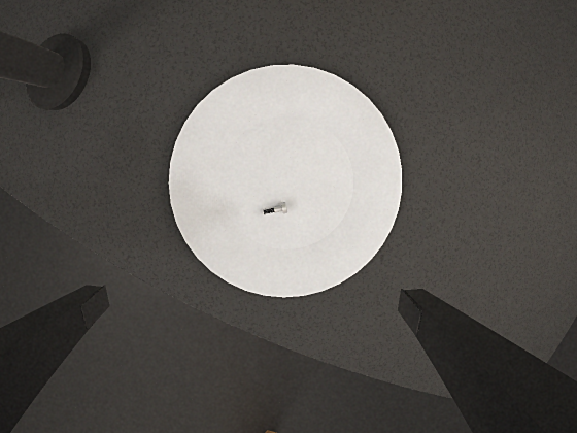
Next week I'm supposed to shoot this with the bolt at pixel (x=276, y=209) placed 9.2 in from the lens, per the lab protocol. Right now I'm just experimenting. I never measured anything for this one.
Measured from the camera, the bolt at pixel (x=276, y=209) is 12 in away.
